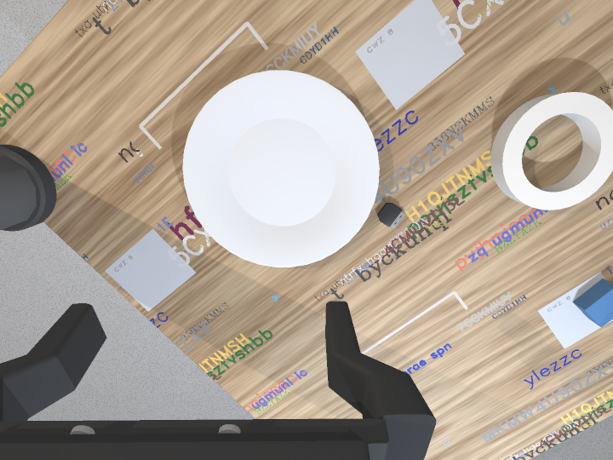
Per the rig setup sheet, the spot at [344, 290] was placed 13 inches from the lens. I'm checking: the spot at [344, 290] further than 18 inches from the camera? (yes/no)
no

